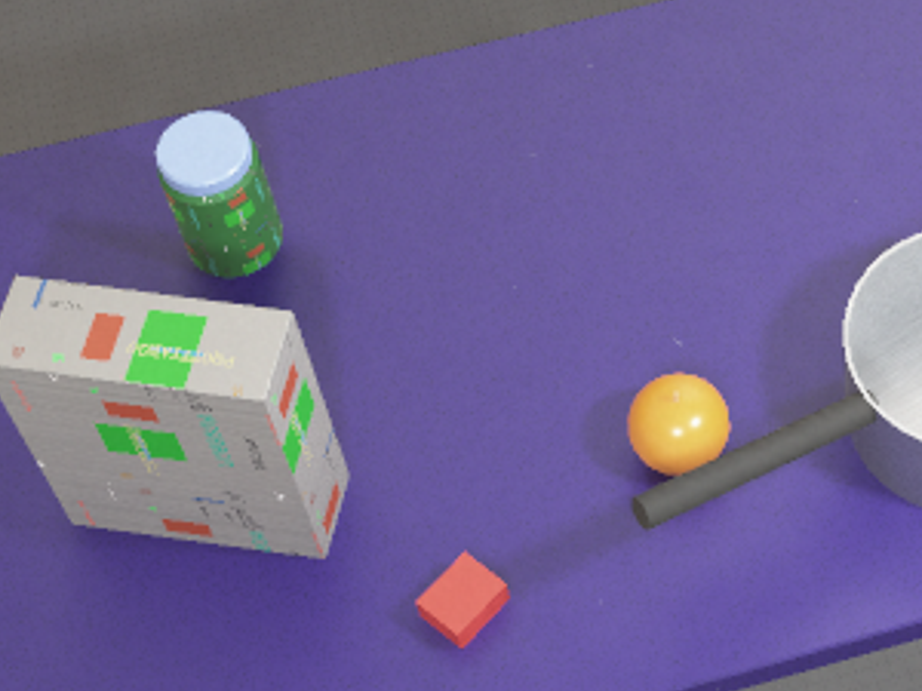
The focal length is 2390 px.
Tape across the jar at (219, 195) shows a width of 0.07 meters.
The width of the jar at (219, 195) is 0.07 meters.
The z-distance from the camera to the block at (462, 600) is 1.65 meters.
